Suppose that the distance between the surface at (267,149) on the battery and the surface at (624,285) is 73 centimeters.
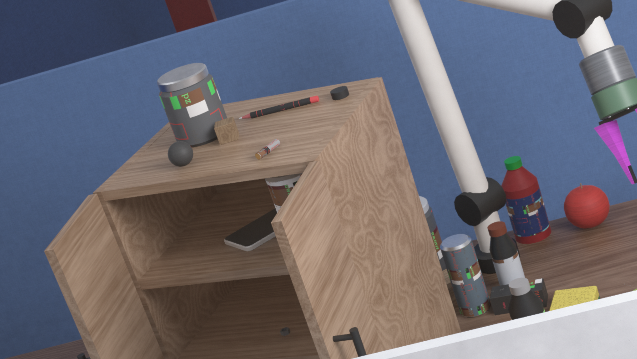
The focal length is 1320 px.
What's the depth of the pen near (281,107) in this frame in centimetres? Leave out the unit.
212

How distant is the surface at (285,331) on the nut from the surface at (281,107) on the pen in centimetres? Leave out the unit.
36

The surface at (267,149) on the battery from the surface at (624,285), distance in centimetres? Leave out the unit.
73

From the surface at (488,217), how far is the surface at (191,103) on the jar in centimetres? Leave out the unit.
67

